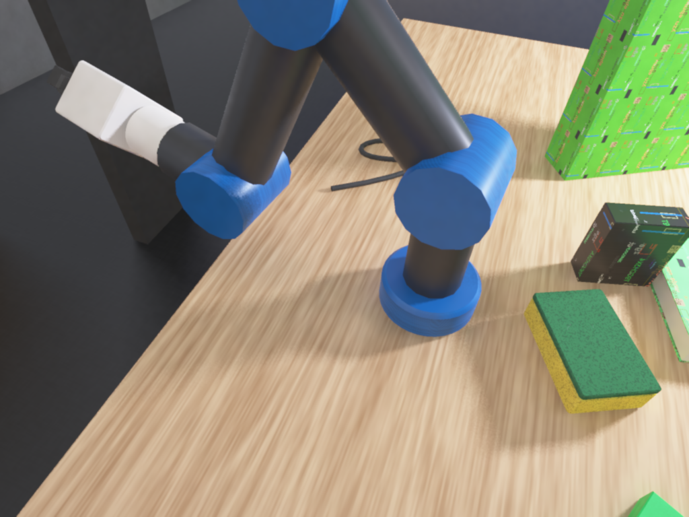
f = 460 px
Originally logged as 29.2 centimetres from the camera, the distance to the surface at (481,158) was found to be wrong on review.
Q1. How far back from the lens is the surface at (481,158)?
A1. 30.6 centimetres

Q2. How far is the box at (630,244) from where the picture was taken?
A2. 42.2 centimetres

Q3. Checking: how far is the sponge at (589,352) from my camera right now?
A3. 37.3 centimetres

